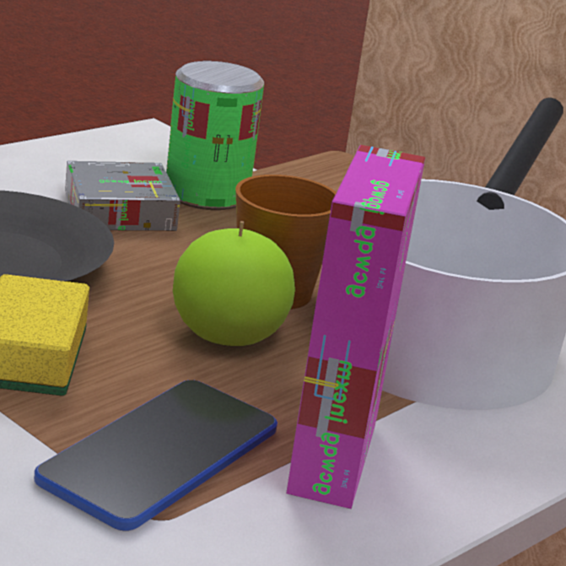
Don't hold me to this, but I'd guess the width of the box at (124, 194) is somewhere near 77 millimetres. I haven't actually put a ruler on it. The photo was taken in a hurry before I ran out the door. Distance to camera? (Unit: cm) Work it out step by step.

Actual size: about 9.3 cm
Opposite edges: (66, 194), (178, 197)
Size in the image = sqrt((178 - 66)^2 + (197 - 194)^2) = 112 px
Focal length: about 1350 px
Distance = focal length * actual size / size in the image = 1350 * 9.3 / 112 = 112.1 cm
